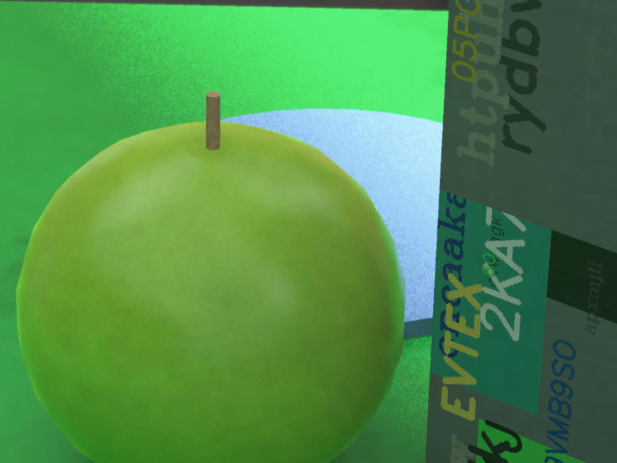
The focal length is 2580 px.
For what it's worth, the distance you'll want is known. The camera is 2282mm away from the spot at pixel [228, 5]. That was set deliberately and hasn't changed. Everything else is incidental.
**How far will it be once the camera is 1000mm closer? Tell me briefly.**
That comes to 1282mm.

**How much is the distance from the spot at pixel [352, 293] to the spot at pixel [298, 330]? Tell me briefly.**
It comes to 13mm.

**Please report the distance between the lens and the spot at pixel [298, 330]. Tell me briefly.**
The depth is 436mm.

